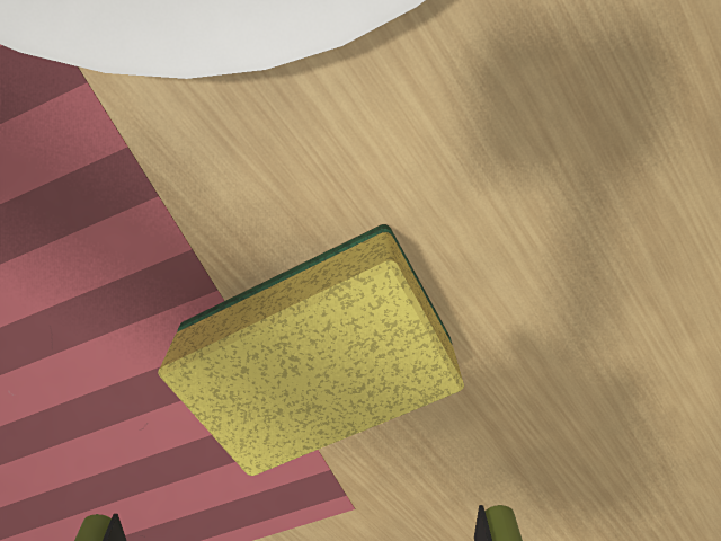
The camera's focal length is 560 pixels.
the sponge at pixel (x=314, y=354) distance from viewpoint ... 186mm
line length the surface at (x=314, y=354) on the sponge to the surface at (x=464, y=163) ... 81mm
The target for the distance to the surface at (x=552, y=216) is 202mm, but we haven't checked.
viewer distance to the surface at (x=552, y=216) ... 199mm
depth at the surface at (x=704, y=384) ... 237mm
